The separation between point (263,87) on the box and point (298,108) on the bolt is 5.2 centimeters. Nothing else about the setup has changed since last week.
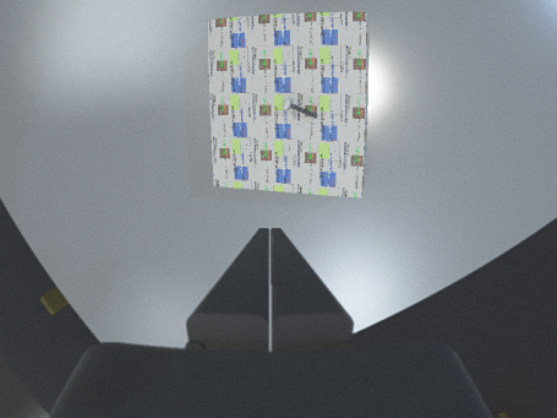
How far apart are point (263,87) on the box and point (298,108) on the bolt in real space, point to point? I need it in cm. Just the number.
5.2

